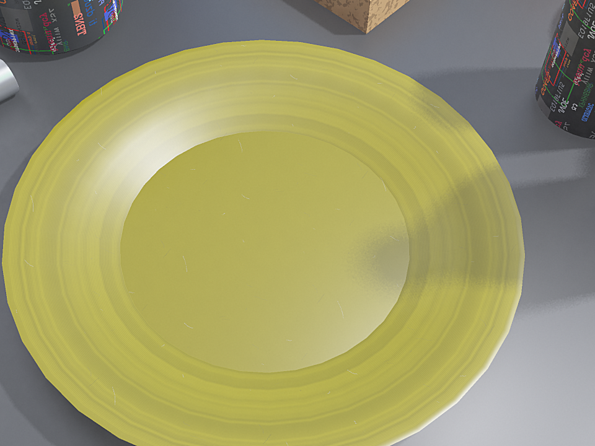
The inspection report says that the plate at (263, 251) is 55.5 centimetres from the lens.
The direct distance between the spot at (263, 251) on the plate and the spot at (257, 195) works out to 4.3 centimetres.
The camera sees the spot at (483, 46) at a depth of 66.9 centimetres.
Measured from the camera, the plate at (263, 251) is 55.5 centimetres away.
